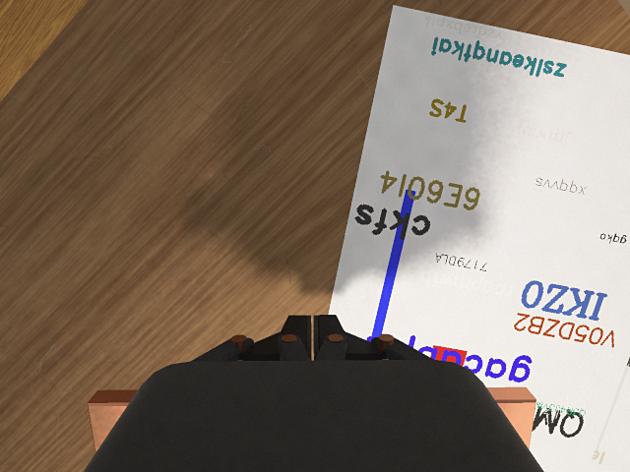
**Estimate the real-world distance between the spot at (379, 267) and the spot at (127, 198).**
10.4 centimetres

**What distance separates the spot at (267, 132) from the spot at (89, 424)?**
15 centimetres

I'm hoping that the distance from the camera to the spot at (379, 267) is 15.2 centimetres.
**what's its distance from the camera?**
16.7 centimetres

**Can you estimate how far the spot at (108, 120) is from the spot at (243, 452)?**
13.7 centimetres

